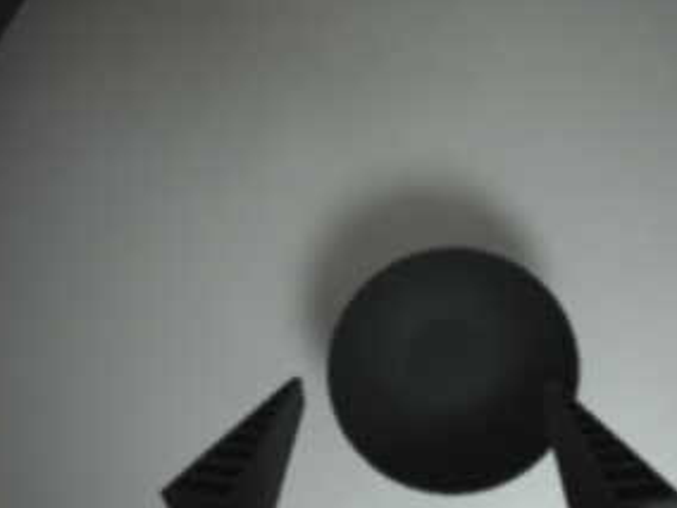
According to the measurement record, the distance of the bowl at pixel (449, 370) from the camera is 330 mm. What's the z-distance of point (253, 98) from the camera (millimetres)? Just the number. 386
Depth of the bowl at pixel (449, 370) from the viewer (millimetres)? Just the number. 330
